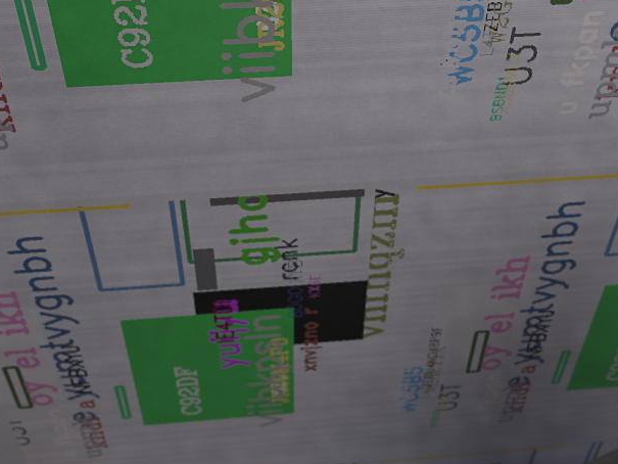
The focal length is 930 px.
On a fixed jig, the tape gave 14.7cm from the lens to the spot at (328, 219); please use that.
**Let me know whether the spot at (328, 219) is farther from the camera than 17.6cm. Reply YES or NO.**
NO.

